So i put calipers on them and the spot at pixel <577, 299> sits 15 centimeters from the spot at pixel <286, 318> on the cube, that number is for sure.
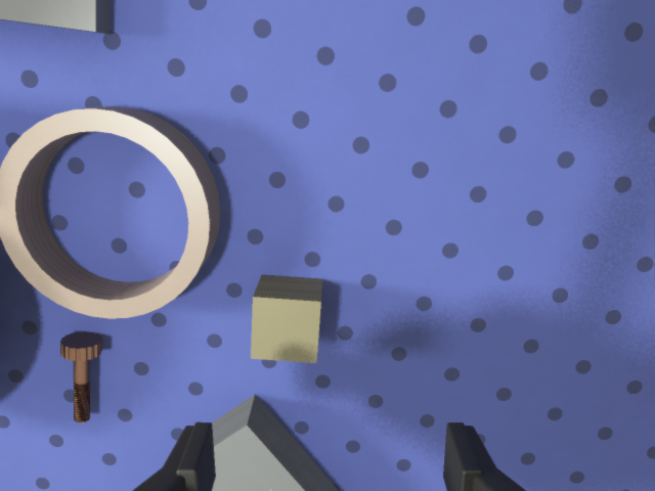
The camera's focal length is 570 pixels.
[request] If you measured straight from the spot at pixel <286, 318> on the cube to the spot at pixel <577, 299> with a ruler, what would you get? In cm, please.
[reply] The answer is 15 centimeters.
